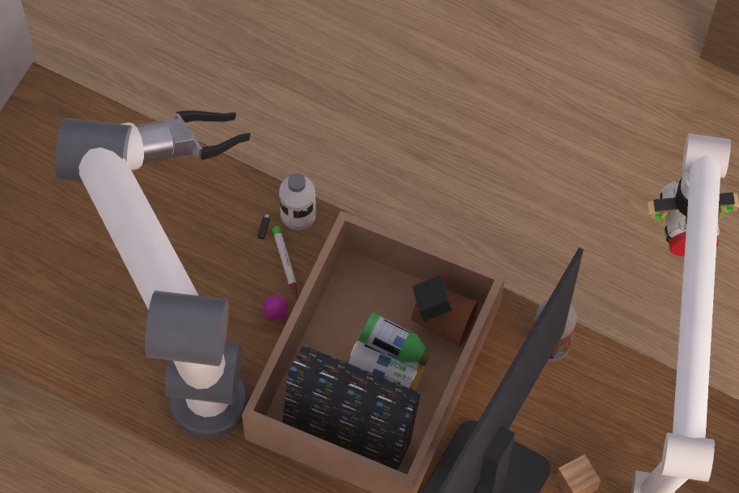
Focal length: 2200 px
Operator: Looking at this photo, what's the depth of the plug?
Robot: 12.6 ft.
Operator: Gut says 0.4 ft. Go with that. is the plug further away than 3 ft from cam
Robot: Yes.
